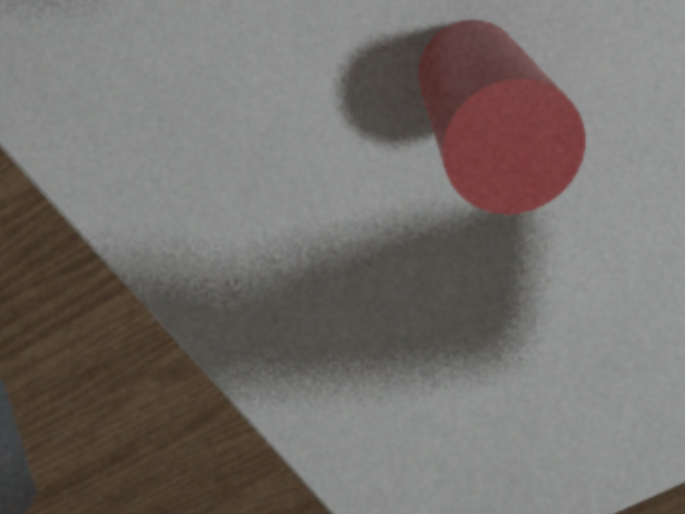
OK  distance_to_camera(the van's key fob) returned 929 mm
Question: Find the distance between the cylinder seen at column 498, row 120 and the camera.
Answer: 97 mm

